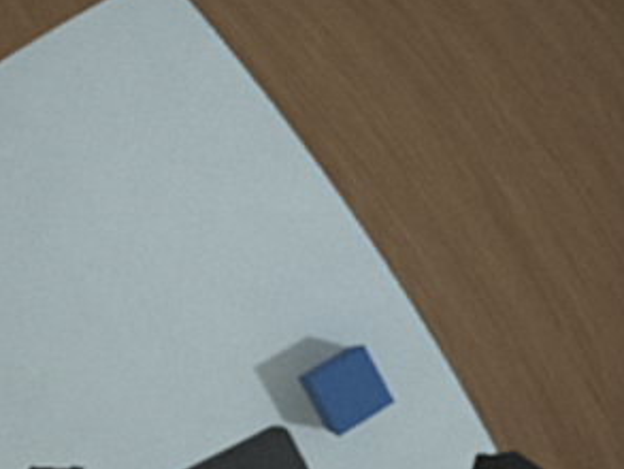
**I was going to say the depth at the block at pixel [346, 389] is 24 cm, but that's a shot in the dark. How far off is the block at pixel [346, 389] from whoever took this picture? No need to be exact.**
26 cm.

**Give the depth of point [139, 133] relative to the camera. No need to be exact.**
31 cm.

